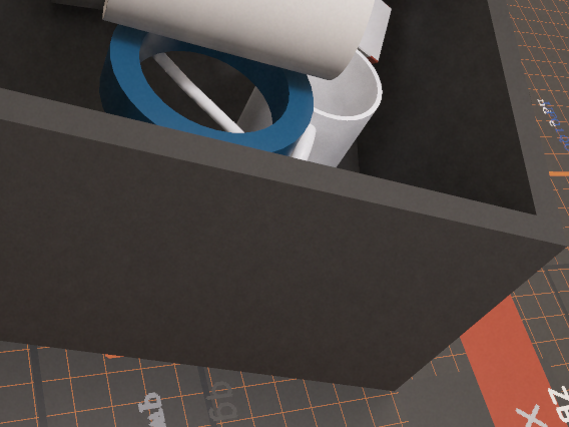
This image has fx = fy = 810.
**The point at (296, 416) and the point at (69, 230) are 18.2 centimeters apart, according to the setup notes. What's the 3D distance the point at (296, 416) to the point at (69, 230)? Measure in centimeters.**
18.2 centimeters

